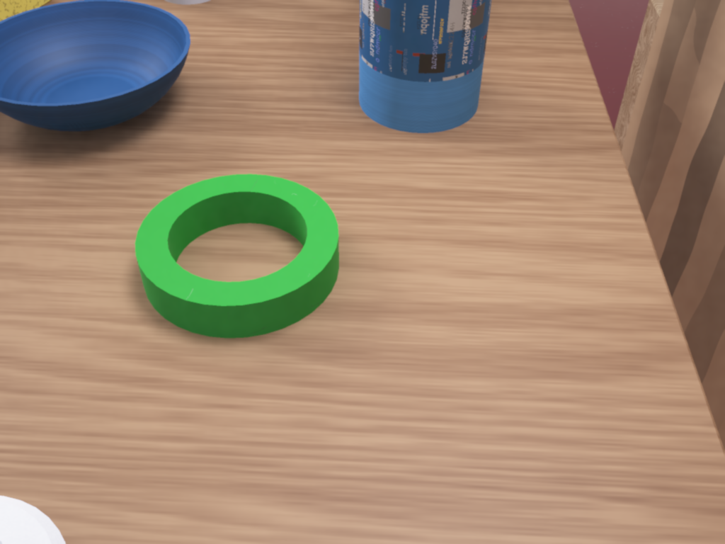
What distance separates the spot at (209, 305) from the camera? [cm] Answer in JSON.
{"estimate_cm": 38.7}

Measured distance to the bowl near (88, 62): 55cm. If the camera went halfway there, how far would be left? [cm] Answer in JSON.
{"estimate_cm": 27.5}

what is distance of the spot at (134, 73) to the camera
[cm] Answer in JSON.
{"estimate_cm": 54.5}

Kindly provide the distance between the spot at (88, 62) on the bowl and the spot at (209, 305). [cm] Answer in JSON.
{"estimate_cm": 28.1}

